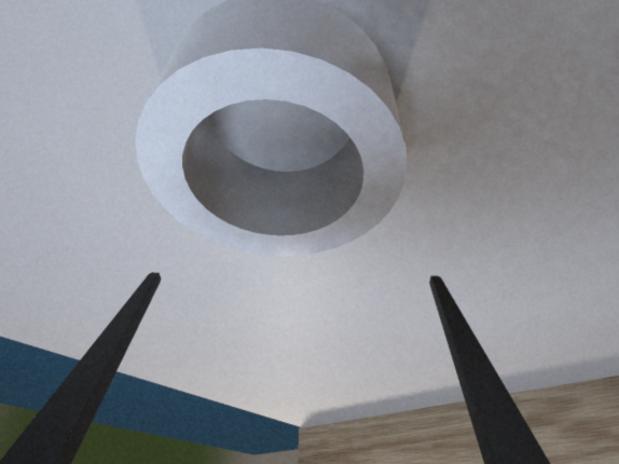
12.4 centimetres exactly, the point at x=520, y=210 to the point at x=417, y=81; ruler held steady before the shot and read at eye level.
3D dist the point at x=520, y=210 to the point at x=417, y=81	12.4 centimetres
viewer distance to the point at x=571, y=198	23.2 centimetres
